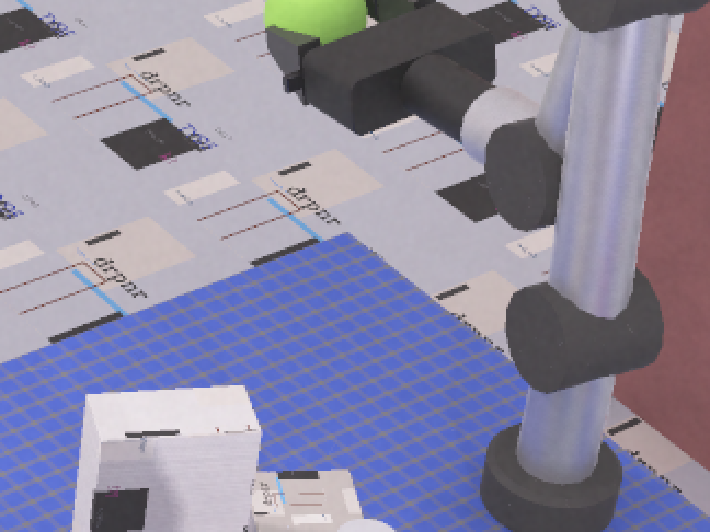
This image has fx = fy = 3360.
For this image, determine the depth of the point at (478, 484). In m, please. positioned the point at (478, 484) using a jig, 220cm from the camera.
2.2 metres
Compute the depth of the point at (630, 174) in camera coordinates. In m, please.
2.03 metres
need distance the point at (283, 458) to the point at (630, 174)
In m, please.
0.33 metres
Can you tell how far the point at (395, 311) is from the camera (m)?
2.34 metres
